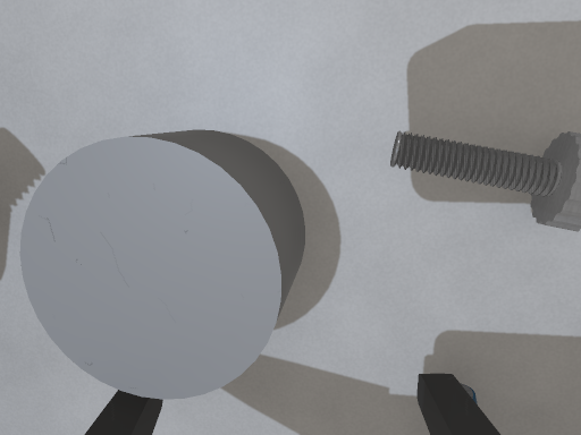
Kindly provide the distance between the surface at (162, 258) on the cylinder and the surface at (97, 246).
0.013 m.
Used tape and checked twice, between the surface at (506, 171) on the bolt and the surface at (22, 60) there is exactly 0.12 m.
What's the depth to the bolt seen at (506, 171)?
0.09 m.
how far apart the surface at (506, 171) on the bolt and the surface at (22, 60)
0.12 m.
